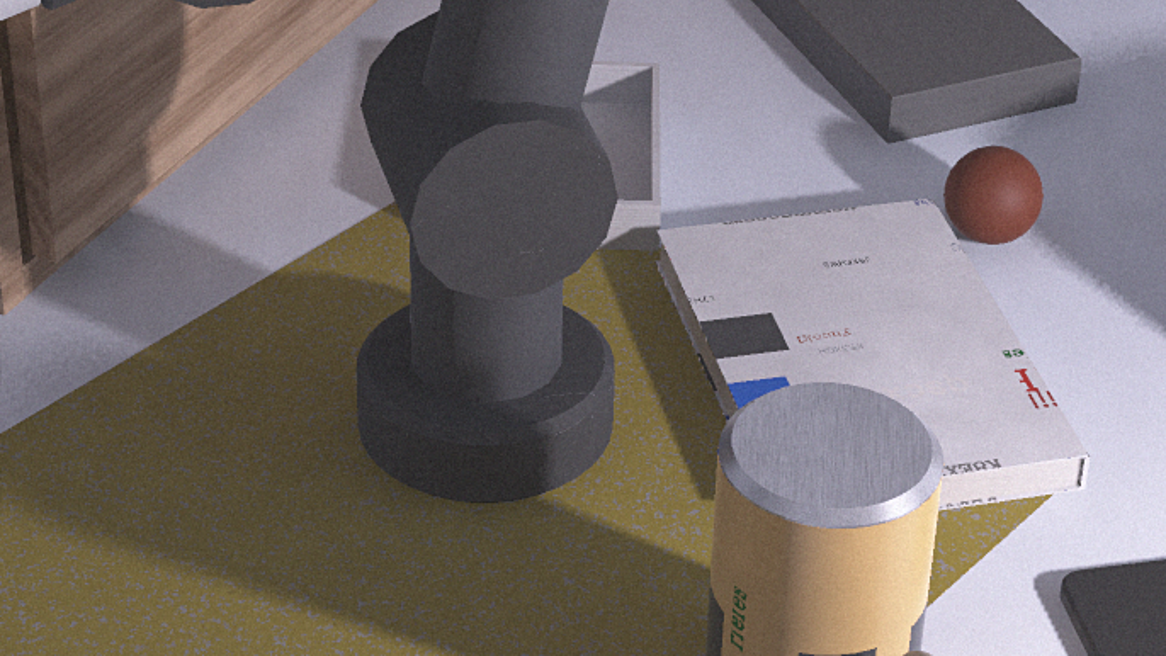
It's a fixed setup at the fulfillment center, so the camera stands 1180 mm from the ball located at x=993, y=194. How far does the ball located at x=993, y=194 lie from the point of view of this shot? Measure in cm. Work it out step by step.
Distance = 118.0 cm (as stated)
Answer: 118.0 cm
